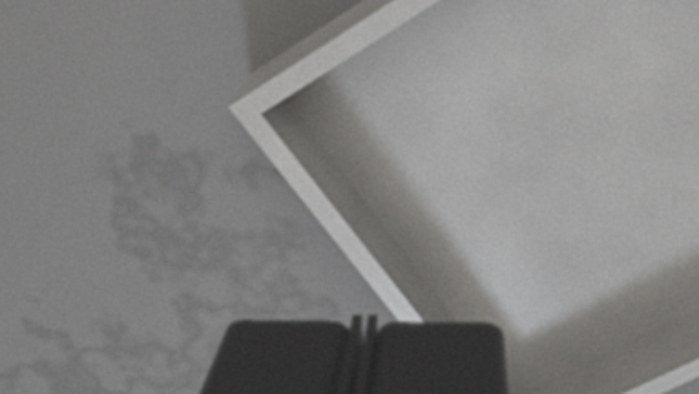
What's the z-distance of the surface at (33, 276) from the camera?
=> 10.6in.
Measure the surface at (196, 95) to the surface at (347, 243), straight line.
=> 2.2in.
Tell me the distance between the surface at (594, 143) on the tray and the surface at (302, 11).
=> 3.2in.
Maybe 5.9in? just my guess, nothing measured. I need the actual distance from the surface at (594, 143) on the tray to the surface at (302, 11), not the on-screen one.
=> 3.2in.
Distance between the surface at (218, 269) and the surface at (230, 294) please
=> 0.4in.
